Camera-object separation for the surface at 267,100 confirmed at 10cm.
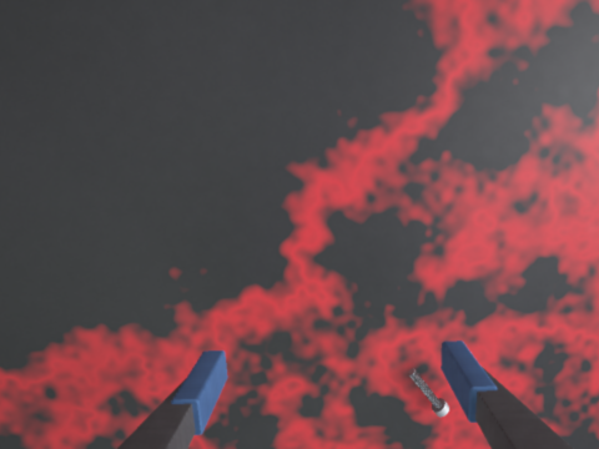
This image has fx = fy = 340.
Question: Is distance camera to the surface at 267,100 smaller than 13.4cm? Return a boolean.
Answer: True

